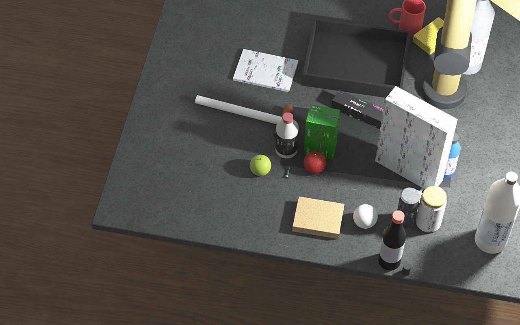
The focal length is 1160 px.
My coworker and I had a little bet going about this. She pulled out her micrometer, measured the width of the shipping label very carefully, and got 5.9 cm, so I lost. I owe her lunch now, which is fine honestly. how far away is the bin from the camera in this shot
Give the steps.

True span ≈ 30.2 cm
Endpoints: (307, 51), (405, 65)
Apparent span = √((405 - 307)² + (65 - 51)²) = 99 px
Distance = focal length × true span / apparent span = 1160 × 30.2 / 99 = 353.9 cm
